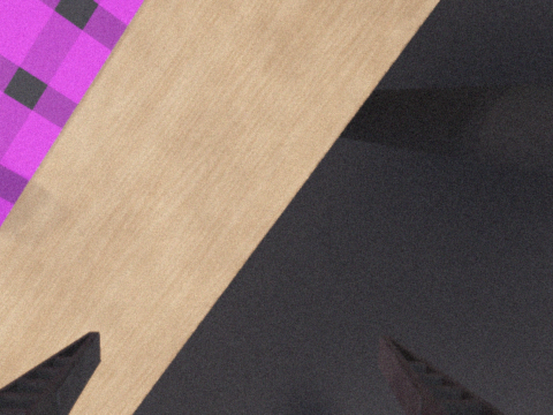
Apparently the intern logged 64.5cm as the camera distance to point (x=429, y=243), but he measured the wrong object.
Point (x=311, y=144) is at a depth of 32.9cm.
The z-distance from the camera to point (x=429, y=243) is 155cm.
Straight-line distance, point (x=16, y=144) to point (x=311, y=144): 19.9cm.
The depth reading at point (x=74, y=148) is 27.9cm.
